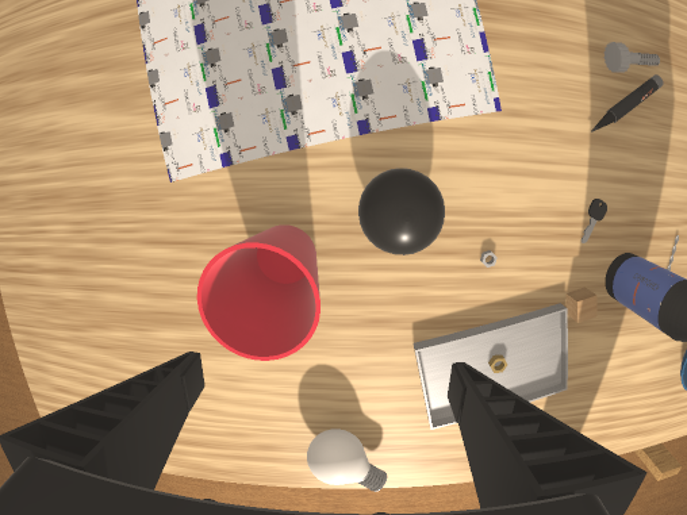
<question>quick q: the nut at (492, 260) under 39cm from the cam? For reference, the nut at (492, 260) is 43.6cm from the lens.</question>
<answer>no</answer>
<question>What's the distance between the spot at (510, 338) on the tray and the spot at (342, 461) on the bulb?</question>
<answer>I get 25.2cm.</answer>
